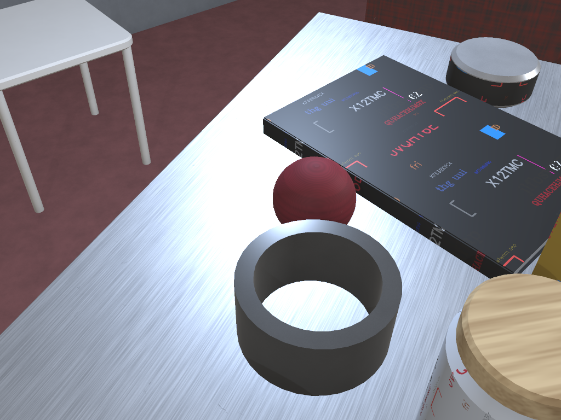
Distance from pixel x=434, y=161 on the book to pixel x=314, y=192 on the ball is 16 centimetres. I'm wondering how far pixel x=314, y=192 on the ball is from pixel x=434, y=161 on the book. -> 16 centimetres
